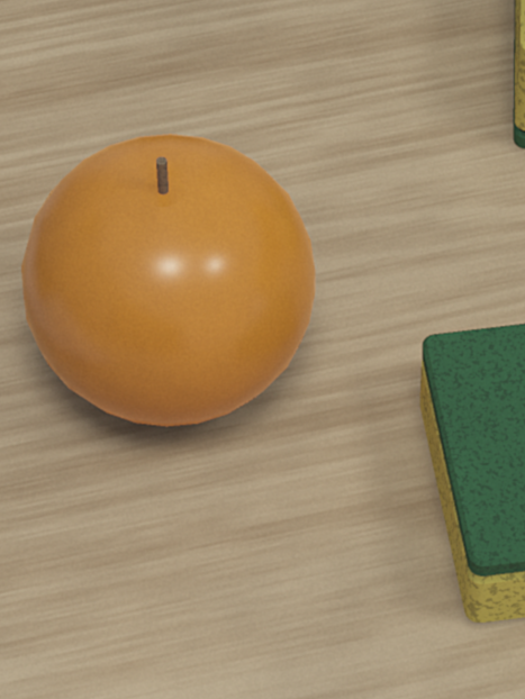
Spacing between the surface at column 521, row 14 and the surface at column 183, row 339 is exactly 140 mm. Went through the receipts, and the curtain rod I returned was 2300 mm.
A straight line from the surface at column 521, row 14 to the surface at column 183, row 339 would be 140 mm long.
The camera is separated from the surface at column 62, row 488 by 731 mm.
